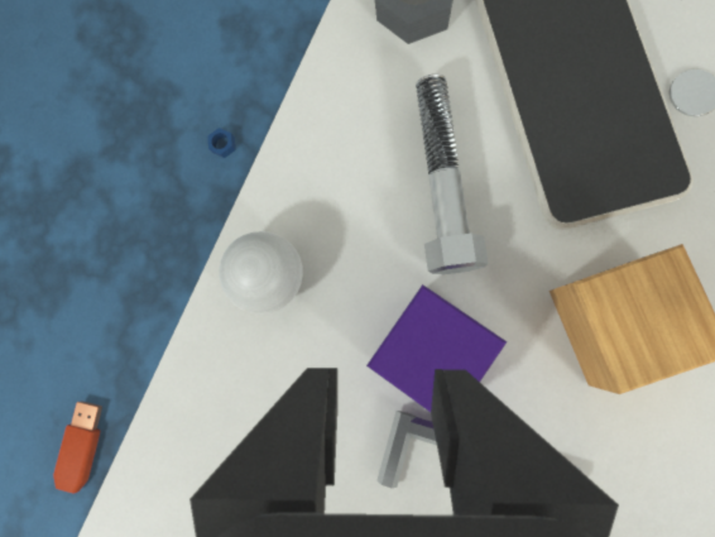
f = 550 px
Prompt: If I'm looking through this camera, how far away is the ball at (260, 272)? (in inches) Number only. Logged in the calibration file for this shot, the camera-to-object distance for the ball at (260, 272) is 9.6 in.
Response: 9.6

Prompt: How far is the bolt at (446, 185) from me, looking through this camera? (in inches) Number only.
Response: 10.2

